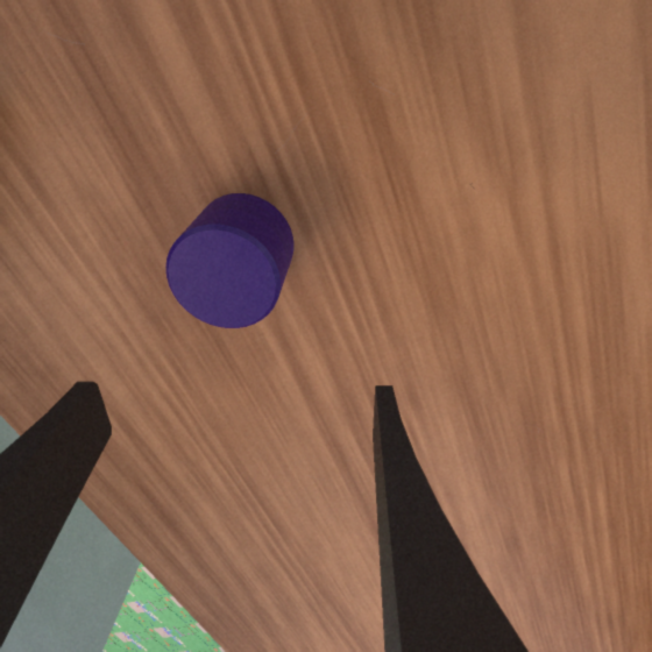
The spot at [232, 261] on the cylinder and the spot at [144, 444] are 14.8 cm apart.
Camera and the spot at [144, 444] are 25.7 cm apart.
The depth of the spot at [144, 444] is 25.7 cm.
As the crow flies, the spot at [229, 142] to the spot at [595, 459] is 22.2 cm.
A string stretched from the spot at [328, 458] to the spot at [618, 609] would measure 22.1 cm.
